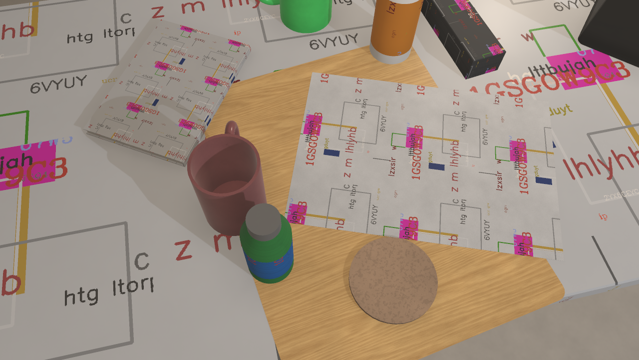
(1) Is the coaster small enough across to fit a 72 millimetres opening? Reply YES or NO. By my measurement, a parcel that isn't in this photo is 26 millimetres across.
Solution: NO.
